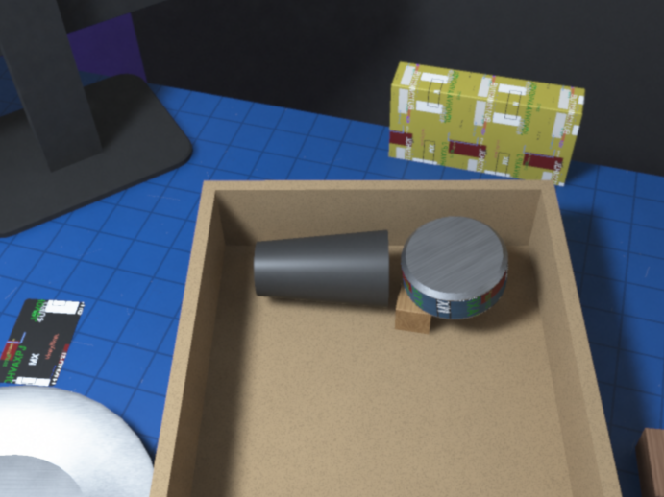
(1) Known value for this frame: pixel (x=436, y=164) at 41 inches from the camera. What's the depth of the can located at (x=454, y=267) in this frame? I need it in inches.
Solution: 32.2 inches
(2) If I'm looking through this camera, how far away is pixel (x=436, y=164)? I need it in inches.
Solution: 41 inches
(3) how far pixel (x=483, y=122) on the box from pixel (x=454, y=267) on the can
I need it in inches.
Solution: 9.2 inches
